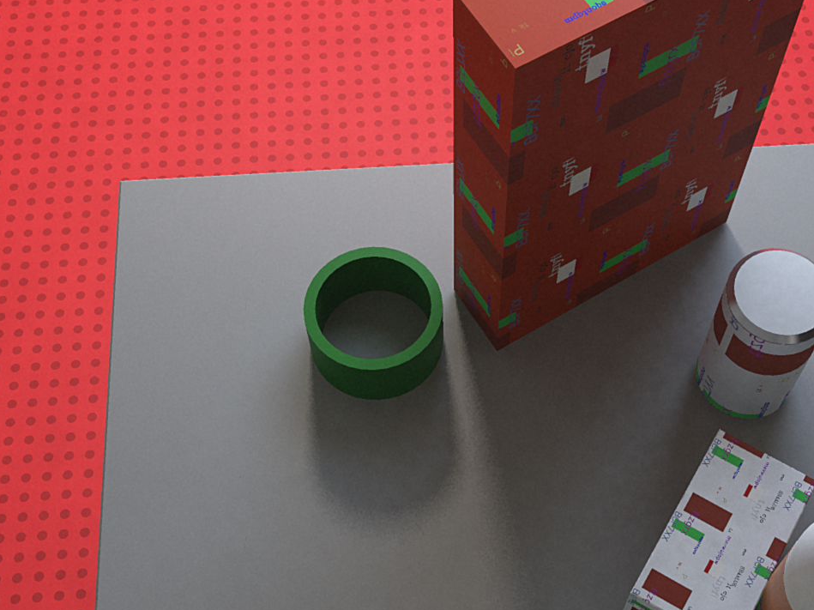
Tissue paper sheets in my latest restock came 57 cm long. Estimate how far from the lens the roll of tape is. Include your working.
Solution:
True span ≈ 9.0 cm
Endpoints: (304, 323), (443, 323)
Span in pixels = 443 - 304 = 139 px
Focal length ≈ 1310 px
Depth = focal length * true span / span in pixels = 1310 * 9.0 / 139 = 84.8 cm
